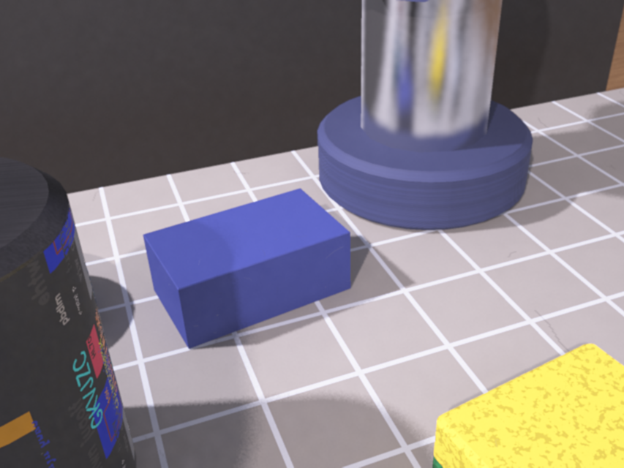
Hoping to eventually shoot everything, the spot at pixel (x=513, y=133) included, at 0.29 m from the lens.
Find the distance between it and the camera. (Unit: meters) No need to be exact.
0.37

